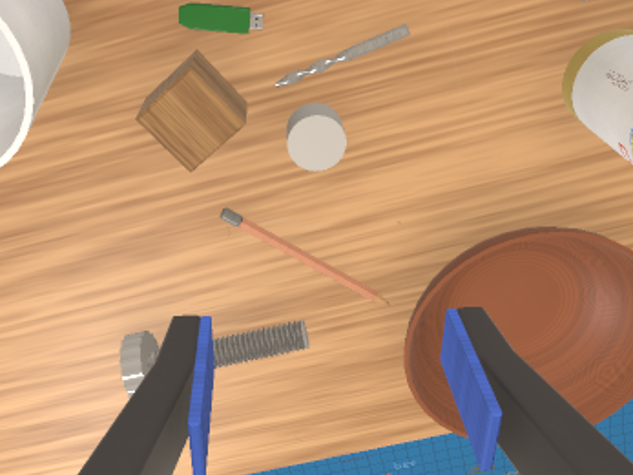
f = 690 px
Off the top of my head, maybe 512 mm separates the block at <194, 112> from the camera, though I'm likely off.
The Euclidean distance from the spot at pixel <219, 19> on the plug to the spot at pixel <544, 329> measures 293 mm.
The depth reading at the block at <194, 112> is 350 mm.
